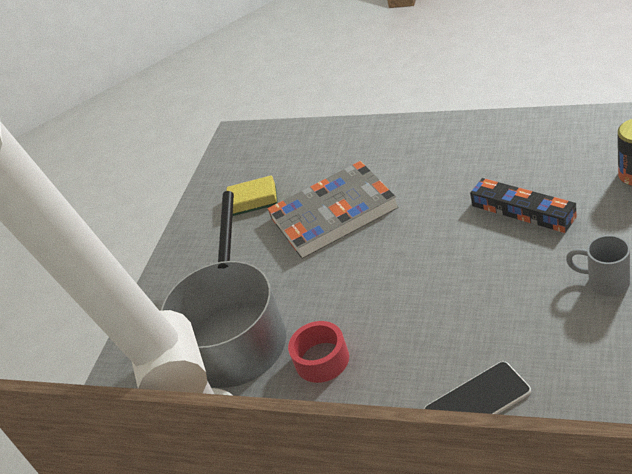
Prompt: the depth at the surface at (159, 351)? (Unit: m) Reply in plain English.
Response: Estimated at 1.28 m.

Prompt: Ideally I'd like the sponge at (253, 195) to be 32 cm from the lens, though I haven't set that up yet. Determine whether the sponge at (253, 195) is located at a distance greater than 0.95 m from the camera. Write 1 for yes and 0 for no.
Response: 1

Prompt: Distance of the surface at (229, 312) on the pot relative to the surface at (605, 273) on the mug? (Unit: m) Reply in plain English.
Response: Straight line: 0.68 m.

